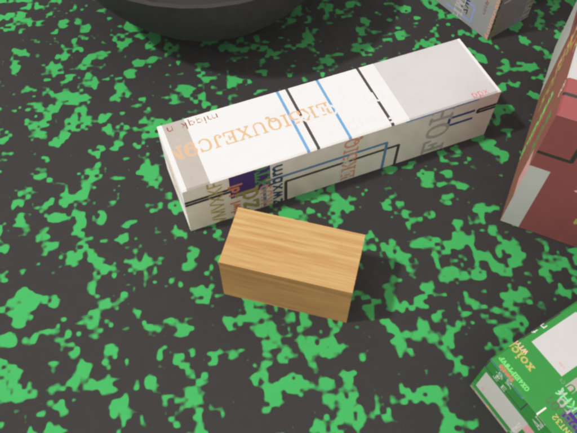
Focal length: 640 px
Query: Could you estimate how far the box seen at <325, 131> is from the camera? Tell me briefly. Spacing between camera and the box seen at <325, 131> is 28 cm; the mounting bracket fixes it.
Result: The depth is 28 cm.
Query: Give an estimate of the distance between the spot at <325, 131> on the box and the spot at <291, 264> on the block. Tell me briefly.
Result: It comes to 7 cm.
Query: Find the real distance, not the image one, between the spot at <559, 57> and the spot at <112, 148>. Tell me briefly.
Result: It comes to 22 cm.
